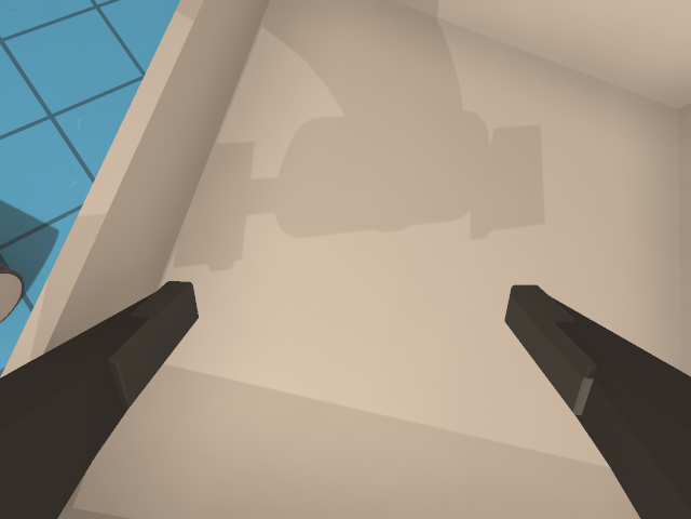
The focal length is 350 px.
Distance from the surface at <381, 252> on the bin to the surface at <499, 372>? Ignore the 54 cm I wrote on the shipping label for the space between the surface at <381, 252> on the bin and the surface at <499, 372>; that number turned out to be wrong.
7 cm
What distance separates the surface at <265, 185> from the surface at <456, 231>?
8.6 cm
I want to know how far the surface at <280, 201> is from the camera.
14.5 cm
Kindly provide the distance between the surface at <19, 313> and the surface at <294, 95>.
13.5 cm
